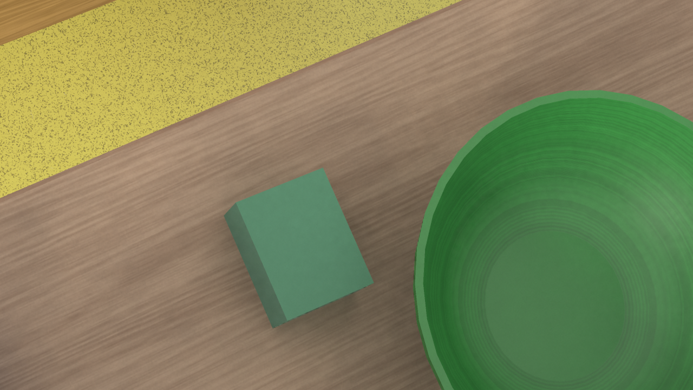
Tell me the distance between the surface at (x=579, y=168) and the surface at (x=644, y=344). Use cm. approx. 7.5 cm
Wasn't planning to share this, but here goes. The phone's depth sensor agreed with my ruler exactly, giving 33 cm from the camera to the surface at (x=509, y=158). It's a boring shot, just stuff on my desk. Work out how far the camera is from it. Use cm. 33 cm
